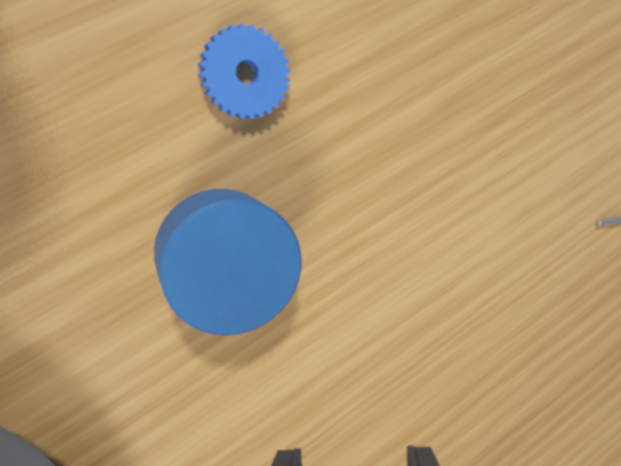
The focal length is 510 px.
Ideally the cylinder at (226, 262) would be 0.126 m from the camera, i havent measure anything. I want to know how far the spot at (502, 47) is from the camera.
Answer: The camera is 0.225 m from the spot at (502, 47).
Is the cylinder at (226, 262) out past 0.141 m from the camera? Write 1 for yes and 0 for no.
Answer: 1
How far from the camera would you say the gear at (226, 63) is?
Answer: Approximately 0.178 m.
